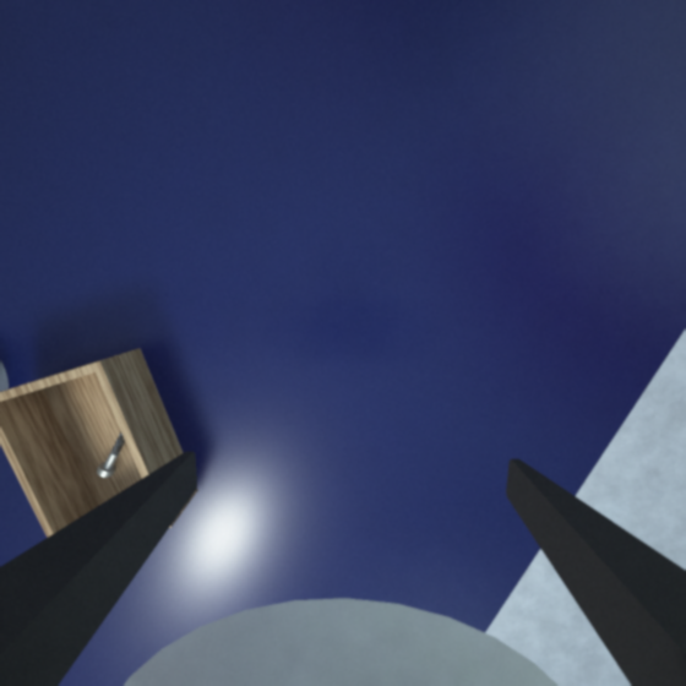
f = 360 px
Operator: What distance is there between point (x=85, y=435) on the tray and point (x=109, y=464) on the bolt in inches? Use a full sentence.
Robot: Measured in 3D, the distance from point (x=85, y=435) on the tray to point (x=109, y=464) on the bolt is 1.2 inches.
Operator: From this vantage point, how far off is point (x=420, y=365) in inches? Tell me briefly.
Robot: The depth of point (x=420, y=365) is 10.1 inches.
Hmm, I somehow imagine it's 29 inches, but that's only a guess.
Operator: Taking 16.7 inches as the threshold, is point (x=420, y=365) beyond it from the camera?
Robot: no
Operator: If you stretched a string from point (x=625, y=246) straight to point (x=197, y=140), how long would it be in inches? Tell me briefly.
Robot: Straight-line distance, point (x=625, y=246) to point (x=197, y=140): 11.4 inches.
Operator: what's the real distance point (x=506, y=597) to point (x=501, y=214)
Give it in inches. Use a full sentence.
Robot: Measured in 3D, the distance from point (x=506, y=597) to point (x=501, y=214) is 11.5 inches.
